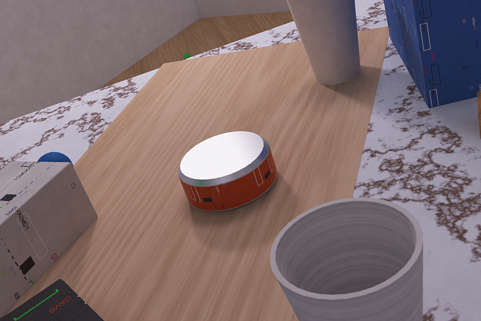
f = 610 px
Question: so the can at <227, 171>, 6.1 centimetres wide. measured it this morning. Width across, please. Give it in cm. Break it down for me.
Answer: True span: about 6.1 cm, as given
Answer: 6.1 cm
